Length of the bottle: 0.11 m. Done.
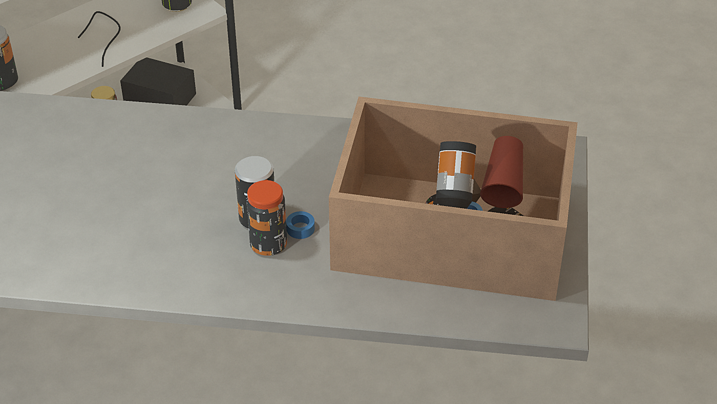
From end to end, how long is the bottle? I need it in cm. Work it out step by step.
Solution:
True size = 11.0 cm (given)
Answer: 11.0 cm
